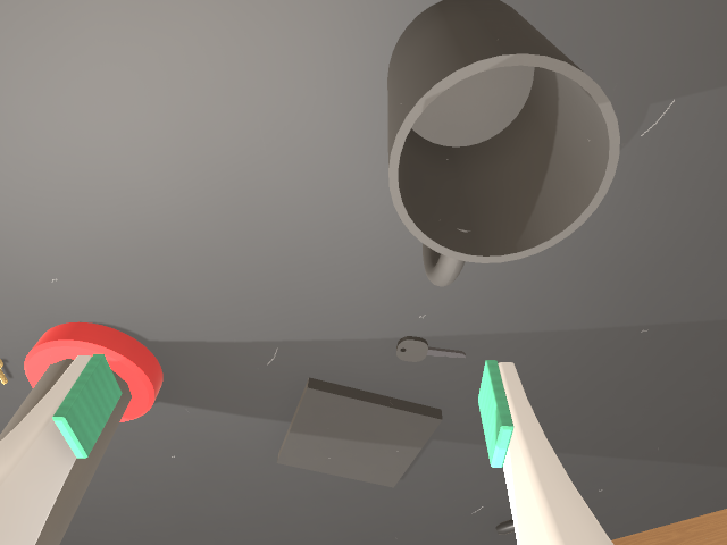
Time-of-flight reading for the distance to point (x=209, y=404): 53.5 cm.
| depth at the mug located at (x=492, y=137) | 33.3 cm |
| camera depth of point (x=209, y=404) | 53.5 cm |
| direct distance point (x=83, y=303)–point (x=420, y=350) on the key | 31.5 cm |
